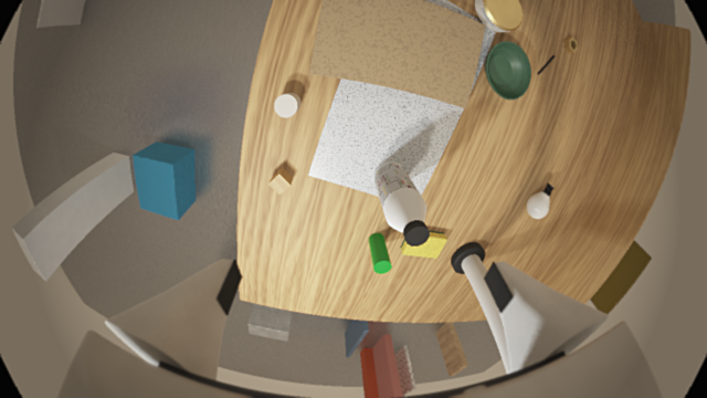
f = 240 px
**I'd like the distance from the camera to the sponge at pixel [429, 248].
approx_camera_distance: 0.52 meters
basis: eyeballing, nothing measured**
Close to 0.483 meters.

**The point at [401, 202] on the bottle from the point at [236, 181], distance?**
Somewhere around 1.357 meters.

